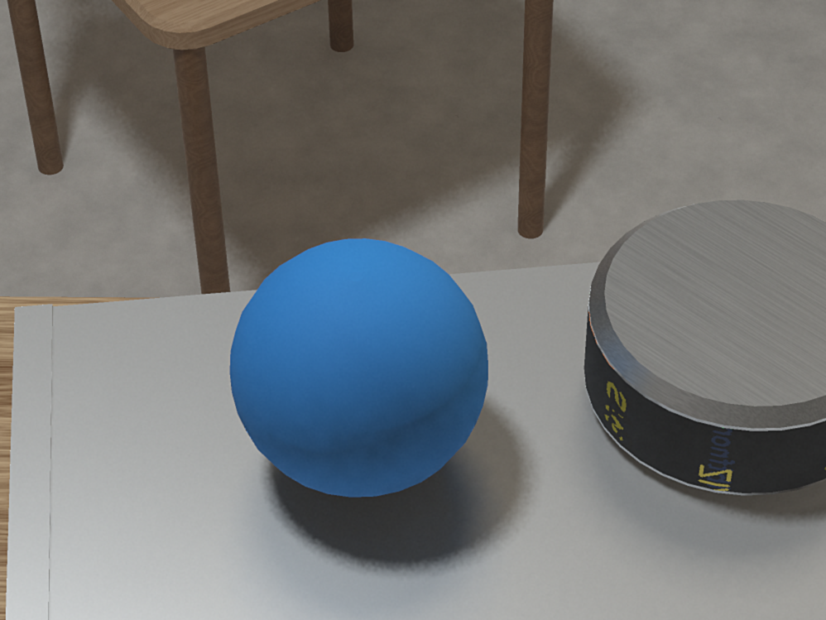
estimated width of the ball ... 0.065 m.
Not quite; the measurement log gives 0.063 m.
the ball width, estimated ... 0.063 m.
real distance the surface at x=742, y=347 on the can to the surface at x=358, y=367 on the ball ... 0.102 m.
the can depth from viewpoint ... 0.55 m.
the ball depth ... 0.511 m.
